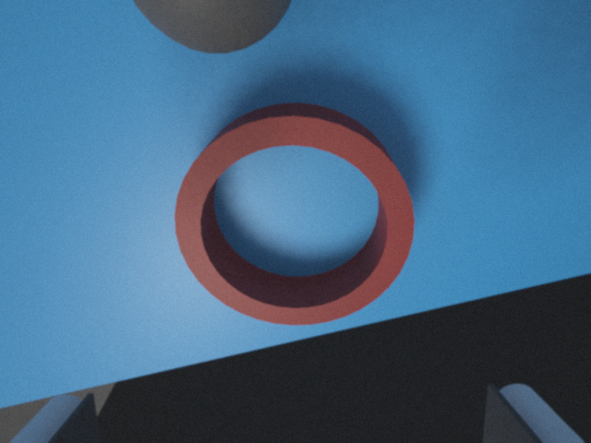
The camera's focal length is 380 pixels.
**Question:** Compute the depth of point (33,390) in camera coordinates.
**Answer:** 24.5 centimeters

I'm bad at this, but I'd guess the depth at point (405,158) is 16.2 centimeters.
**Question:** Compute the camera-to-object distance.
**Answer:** 16.1 centimeters

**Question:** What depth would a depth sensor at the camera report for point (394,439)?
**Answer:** 46.2 centimeters

